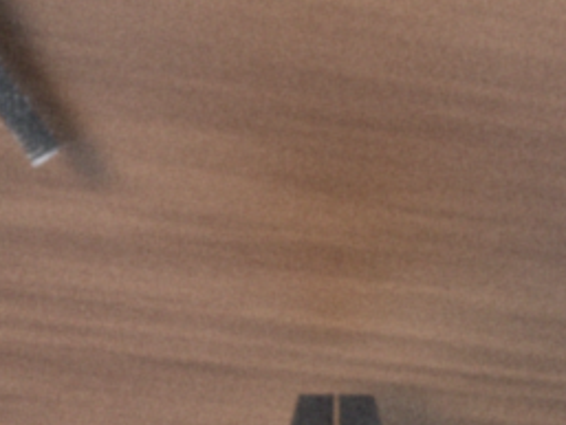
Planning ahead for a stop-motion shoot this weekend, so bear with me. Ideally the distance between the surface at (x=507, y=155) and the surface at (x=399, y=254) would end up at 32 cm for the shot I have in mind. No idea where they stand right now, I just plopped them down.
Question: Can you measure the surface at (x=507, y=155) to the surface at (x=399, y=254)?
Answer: About 2.4 cm apart.

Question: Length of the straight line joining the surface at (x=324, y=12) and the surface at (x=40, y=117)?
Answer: Approximately 4.7 cm.

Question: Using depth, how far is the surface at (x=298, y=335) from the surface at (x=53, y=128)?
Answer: Looks like 5.5 cm.

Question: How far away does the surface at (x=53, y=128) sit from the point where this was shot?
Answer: The depth is 9.9 cm.

